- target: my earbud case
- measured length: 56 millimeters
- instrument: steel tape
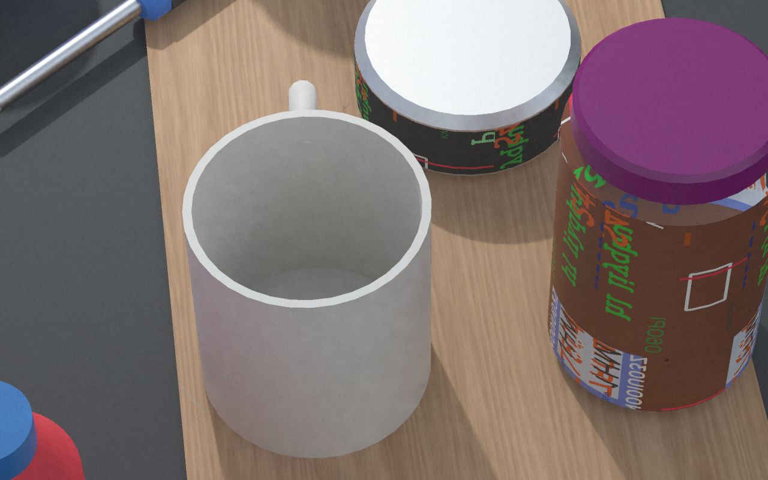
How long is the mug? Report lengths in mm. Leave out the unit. 130
